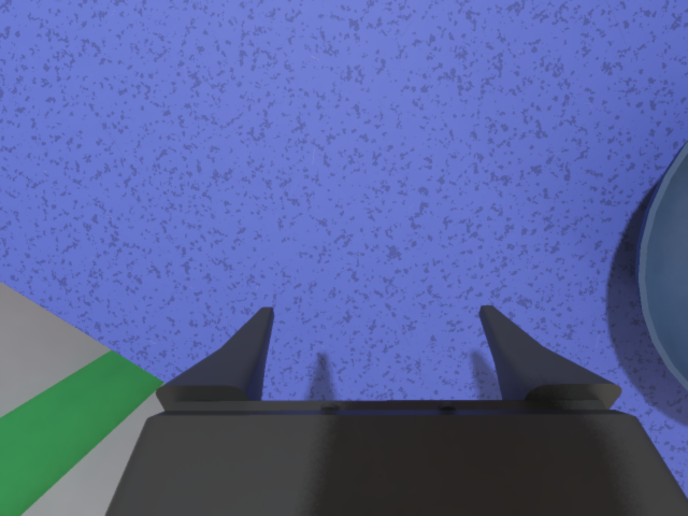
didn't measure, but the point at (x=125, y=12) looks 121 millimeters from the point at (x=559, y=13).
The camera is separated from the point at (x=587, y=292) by 232 millimeters.
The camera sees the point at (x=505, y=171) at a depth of 223 millimeters.
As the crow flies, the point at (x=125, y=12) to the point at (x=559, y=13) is 243 millimeters.
